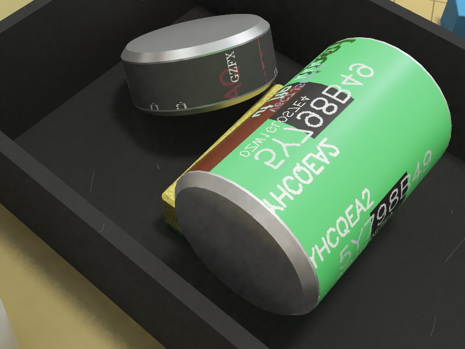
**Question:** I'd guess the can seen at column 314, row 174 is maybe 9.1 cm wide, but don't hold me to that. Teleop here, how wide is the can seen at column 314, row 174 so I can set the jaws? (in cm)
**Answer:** 7cm

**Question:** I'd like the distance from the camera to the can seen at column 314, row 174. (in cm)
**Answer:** It's 23.3cm away.

